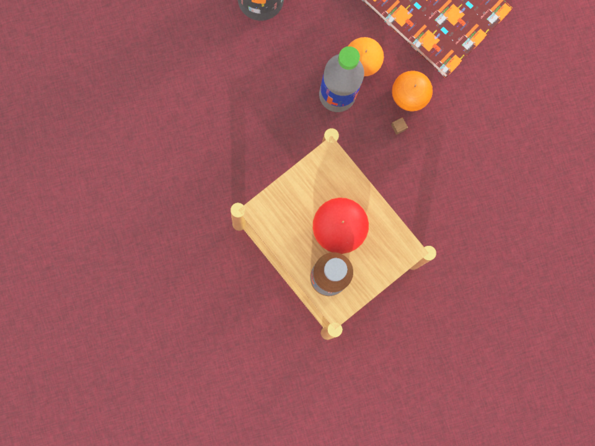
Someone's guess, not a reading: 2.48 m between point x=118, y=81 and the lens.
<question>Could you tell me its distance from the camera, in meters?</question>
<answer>Around 1.89 m.</answer>
